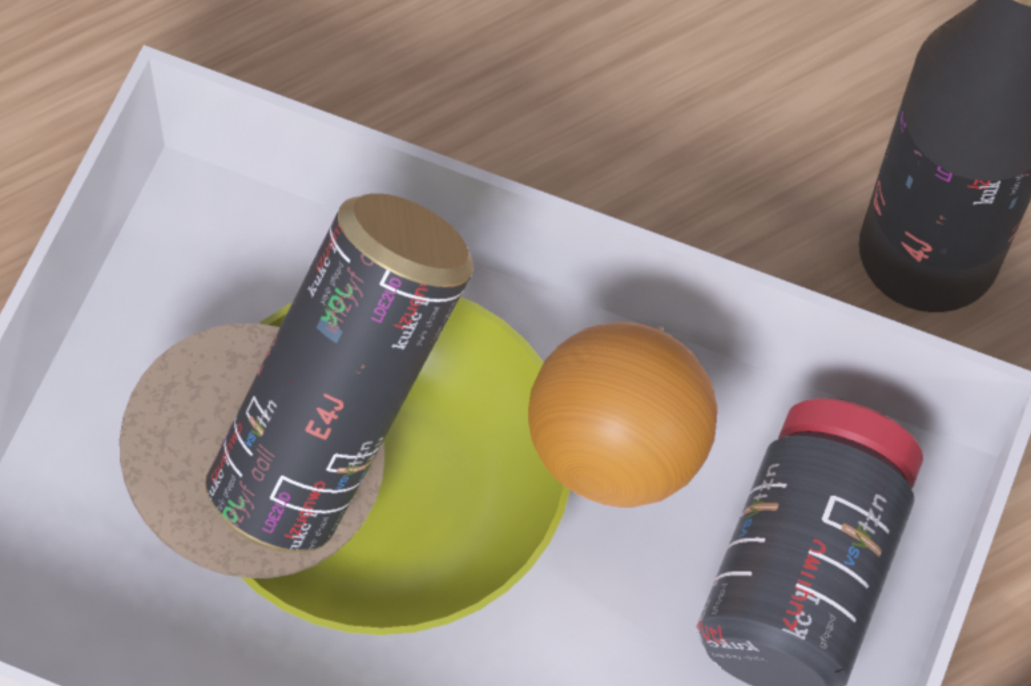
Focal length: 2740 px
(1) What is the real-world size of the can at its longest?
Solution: The longest visible dimension of the can is 140 mm.
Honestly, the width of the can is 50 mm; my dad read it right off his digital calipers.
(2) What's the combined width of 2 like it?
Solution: That comes to 100 mm.
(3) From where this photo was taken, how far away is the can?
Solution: The depth of the can is 949 mm.
